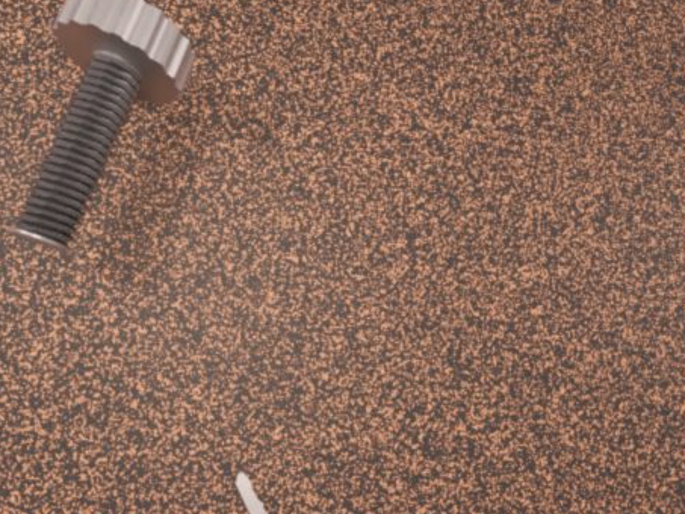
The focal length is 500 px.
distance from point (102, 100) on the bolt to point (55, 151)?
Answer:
around 25 mm
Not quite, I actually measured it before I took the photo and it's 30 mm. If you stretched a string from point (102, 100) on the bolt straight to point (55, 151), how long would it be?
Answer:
30 mm
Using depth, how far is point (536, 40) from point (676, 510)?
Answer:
around 284 mm
